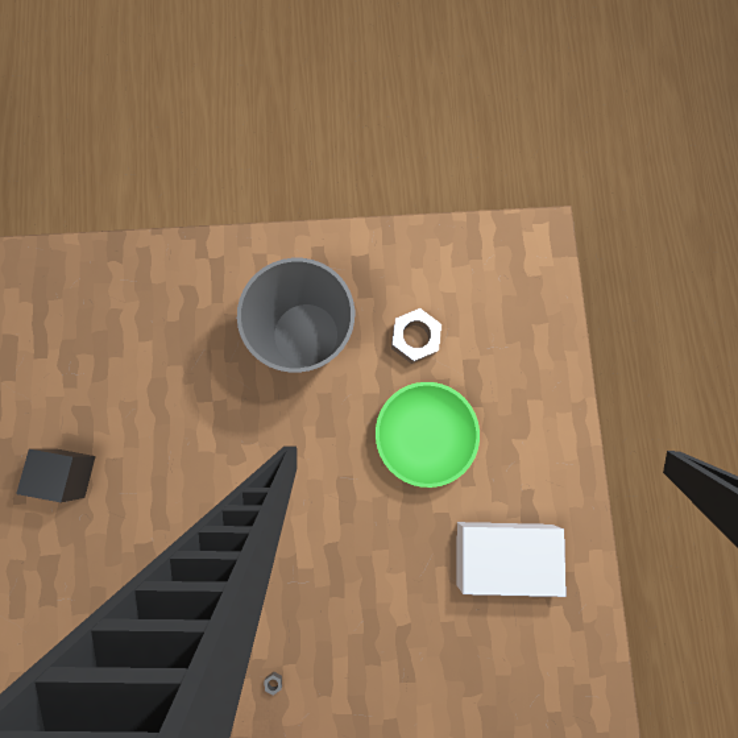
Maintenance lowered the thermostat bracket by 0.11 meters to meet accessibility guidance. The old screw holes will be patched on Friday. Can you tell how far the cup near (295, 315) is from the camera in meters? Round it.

0.45

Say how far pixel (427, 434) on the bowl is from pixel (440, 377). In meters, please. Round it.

0.05

